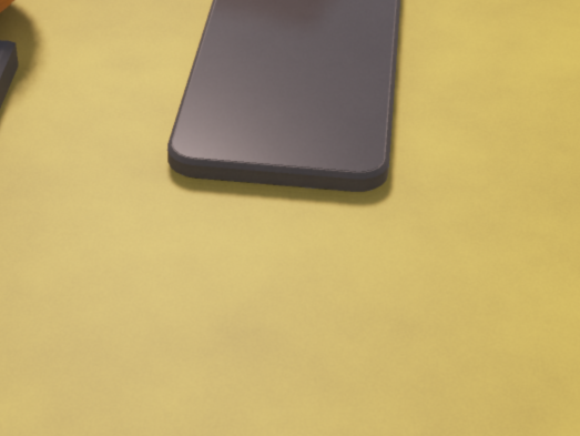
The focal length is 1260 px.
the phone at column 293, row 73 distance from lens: 45.3 centimeters.
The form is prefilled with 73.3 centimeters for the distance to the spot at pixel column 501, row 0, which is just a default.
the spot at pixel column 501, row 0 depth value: 51.5 centimeters.
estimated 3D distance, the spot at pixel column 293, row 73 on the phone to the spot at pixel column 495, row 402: 15.8 centimeters.
